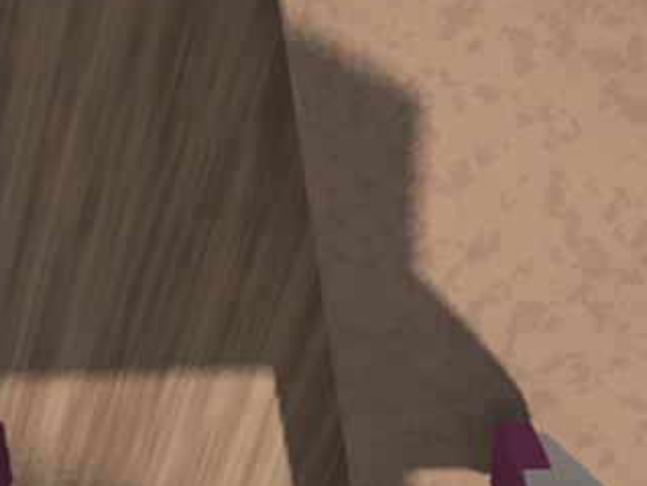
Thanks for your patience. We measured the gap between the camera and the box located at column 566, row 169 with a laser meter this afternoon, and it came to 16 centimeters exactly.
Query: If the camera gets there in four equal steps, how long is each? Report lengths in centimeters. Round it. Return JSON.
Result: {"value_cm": 4}
